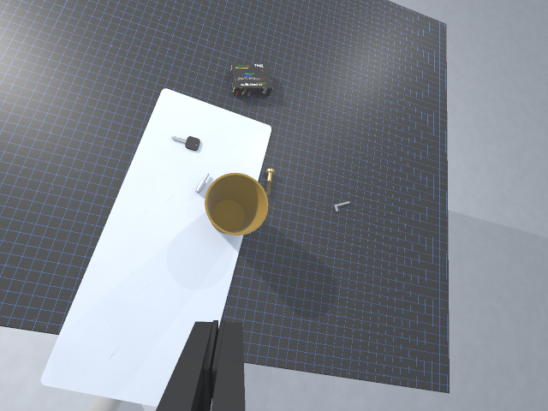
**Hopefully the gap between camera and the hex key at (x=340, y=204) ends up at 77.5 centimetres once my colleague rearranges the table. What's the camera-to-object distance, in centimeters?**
Around 51.2 centimetres

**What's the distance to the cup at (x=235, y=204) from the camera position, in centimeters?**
Around 44.7 centimetres

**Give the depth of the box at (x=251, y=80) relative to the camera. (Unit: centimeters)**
Around 49.3 centimetres

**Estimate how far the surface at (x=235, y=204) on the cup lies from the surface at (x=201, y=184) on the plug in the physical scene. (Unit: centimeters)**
Around 6.7 centimetres

